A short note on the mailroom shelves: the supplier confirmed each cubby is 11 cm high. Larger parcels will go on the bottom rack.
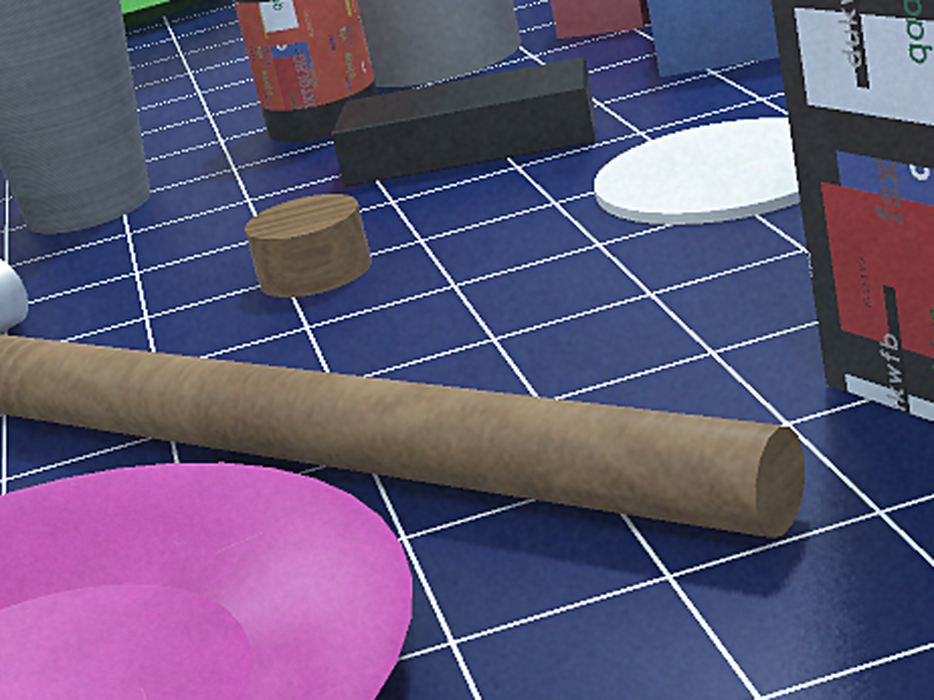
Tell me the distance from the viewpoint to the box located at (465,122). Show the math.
Actual size ≈ 10.2 cm
Opposite edges: (333, 146), (590, 99)
Size in pixels = sqrt((590 - 333)^2 + (146 - 99)^2) = 261 px
Focal length ≈ 1750 px
Distance from the camera = focal length * actual size / size in pixels = 1750 * 10.2 / 261 = 68.4 cm
